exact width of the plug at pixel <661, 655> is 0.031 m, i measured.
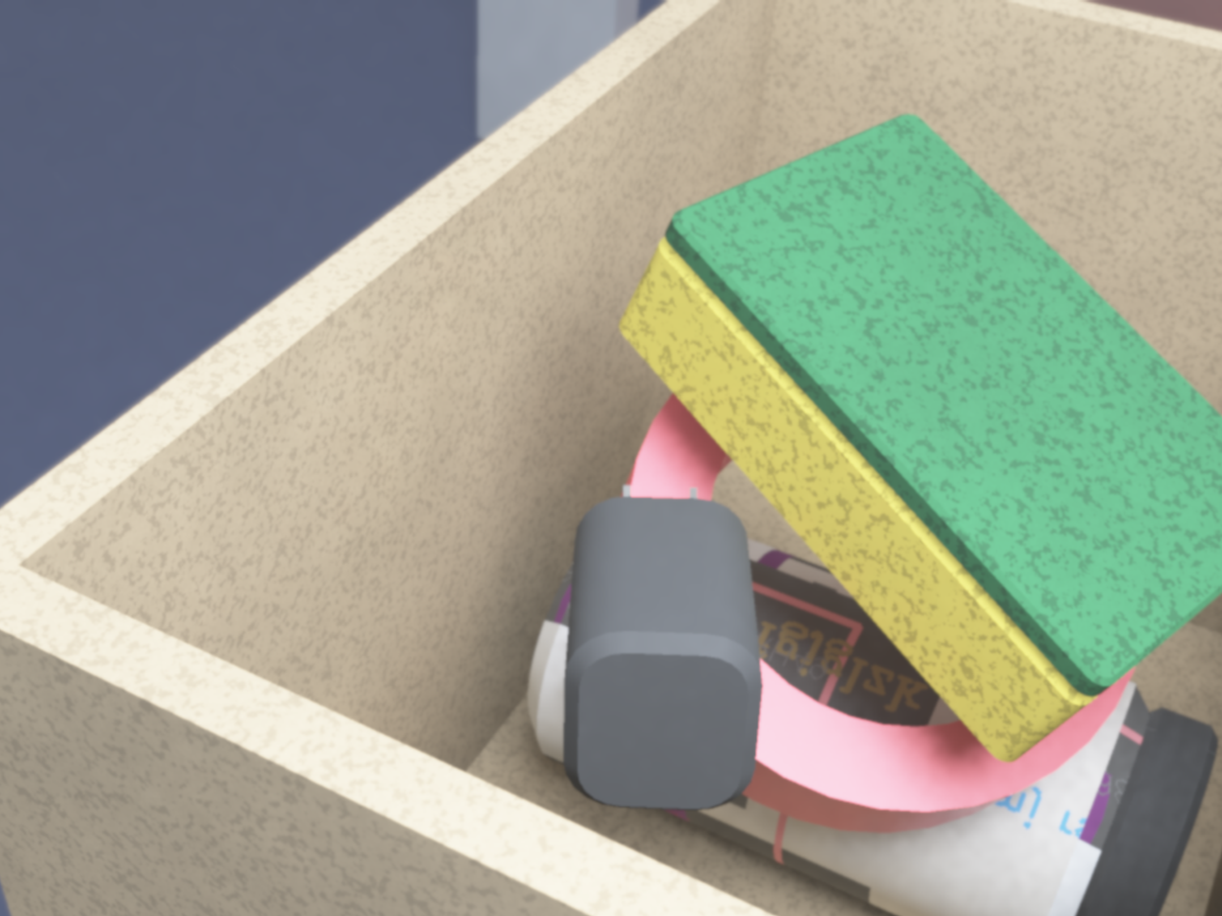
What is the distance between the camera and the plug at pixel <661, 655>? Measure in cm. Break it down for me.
Physical span = 3.1 cm, as given
Endpoints: (567, 644), (758, 651)
Span in pixels = √((758 - 567)² + (651 - 644)²) = 191 px
Focal length ≈ 1550 px
Depth = focal length × physical span / span in pixels = 1550 × 3.1 / 191 = 25.2 cm
